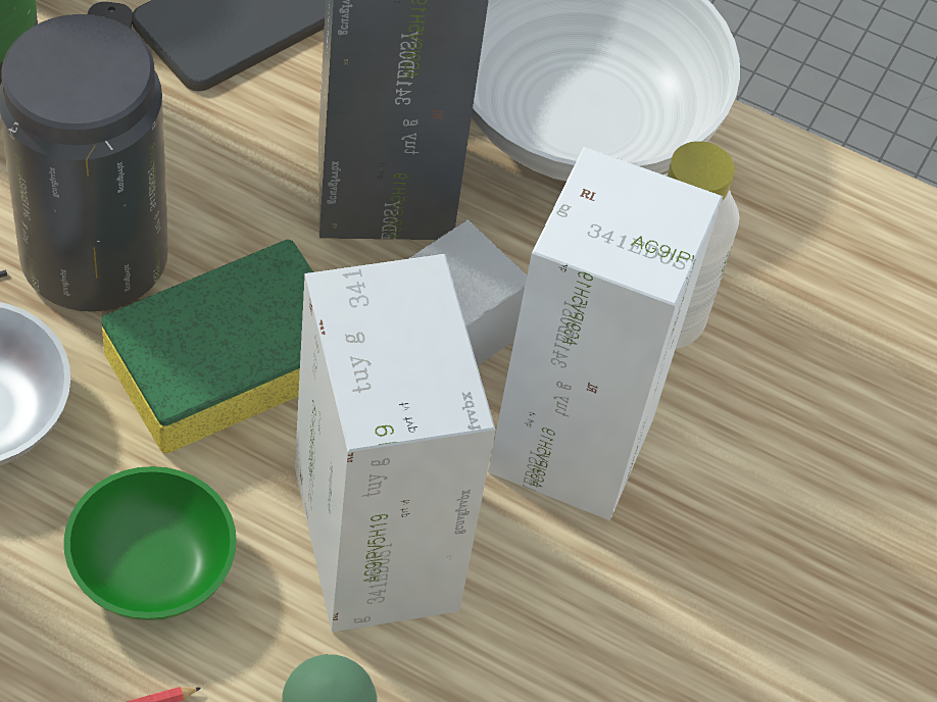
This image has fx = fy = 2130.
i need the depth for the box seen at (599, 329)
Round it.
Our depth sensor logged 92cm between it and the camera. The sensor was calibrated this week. 92cm.
